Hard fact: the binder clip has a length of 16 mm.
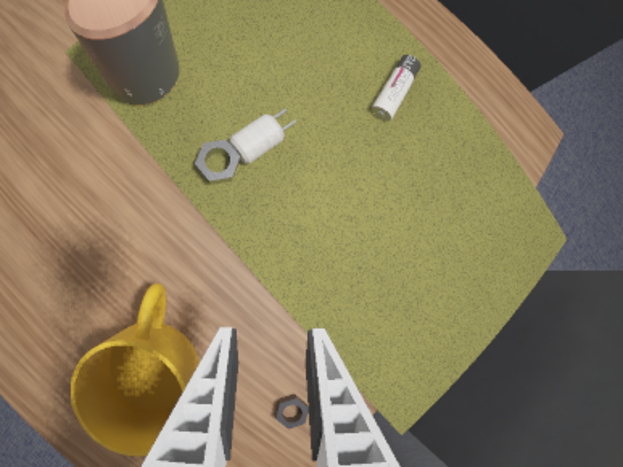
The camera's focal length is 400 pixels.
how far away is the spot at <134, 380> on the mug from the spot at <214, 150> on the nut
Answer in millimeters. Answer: 207 mm
